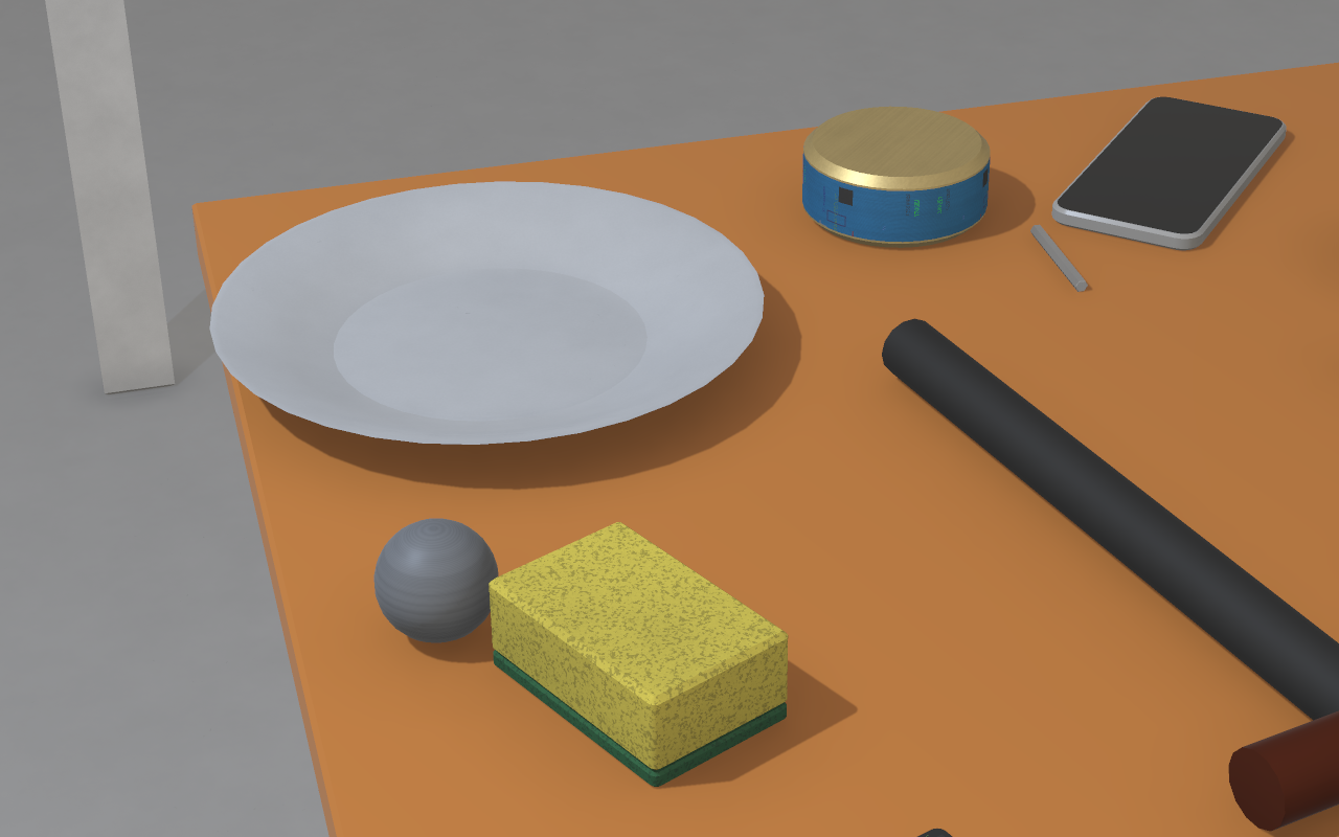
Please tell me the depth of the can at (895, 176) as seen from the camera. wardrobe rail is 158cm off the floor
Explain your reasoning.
Real size ≈ 8.4 cm
Edge pixels: (802, 177), (989, 177)
Size in the image = 989 − 802 = 187 px
Focal length ≈ 2450 px
Distance = focal length × real size / size in the image = 2450 × 8.4 / 187 = 110.1 cm
